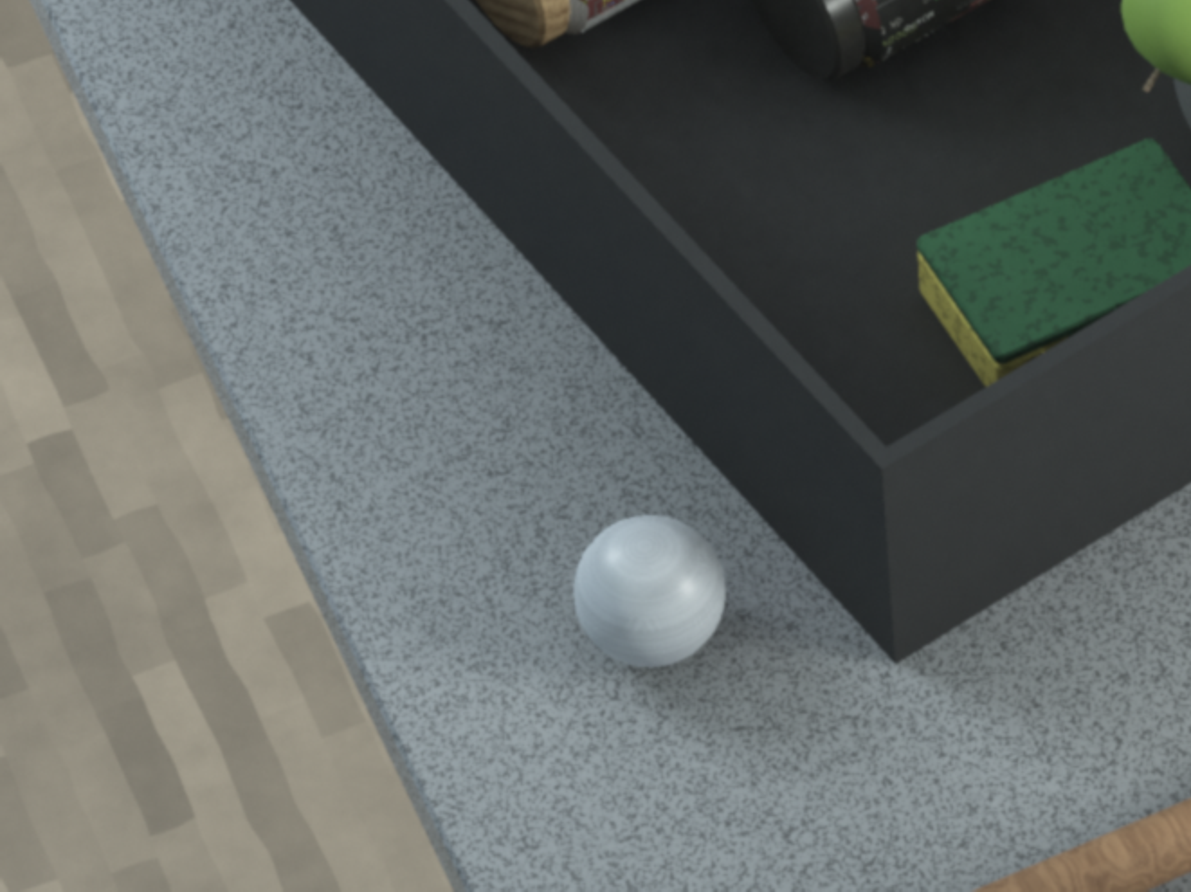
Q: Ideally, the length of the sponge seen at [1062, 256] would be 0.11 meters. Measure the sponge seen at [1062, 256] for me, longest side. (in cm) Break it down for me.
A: Depth ≈ 270.4 cm
Opposite edges: (941, 319), (1181, 175)
Apparent size = √((1181 − 941)² + (319 − 175)²) = 280 px
Focal length ≈ 7000 px
Real size = depth × apparent size ÷ focal length = 270.4 × 280 ÷ 7000 = 10.8 cm
